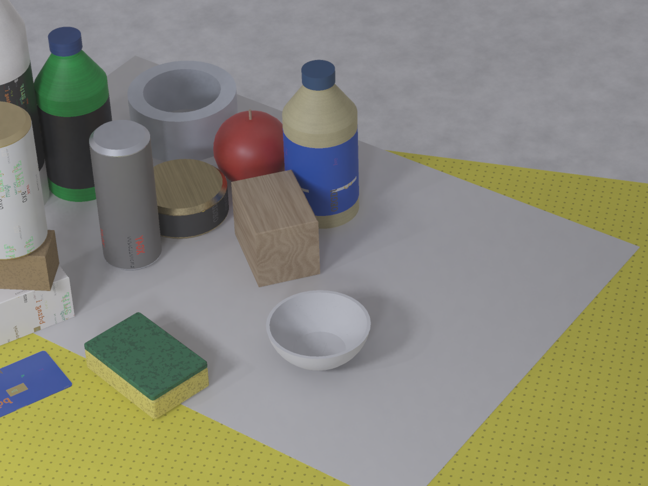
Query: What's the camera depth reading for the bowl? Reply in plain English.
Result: Seen from the camera, the bowl lies at a depth of 1.65 m.
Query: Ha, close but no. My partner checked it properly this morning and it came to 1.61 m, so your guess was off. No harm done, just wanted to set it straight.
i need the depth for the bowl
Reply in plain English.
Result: In camera coordinates, the bowl has a depth of 1.61 m.
